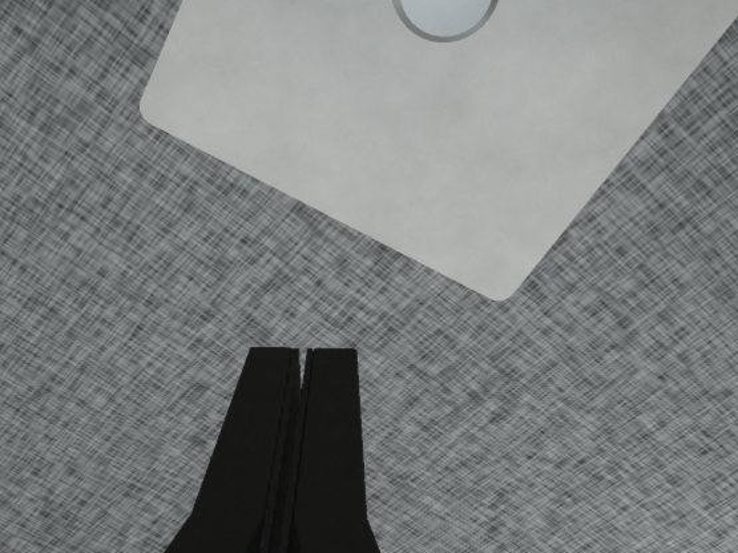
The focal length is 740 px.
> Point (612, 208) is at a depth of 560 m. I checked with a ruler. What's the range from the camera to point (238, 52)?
About 505 millimeters
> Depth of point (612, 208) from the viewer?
560 m can't be right. It looks like about 560 millimeters.
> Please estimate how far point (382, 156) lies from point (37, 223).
About 274 millimeters
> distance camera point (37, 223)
About 579 millimeters
